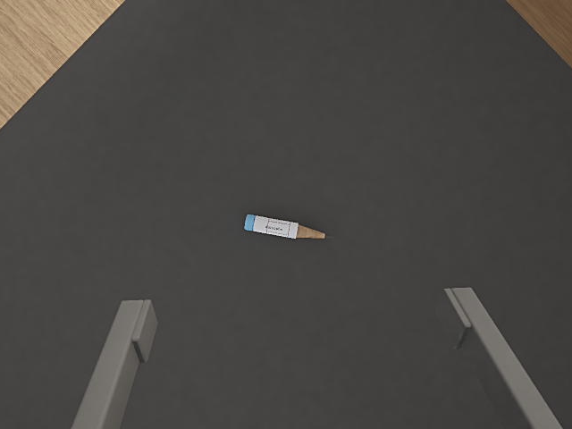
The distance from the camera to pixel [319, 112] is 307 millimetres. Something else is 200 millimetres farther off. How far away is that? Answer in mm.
507
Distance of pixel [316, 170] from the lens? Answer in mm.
308
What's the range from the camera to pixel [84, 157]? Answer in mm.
309
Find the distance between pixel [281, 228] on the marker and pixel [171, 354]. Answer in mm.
147
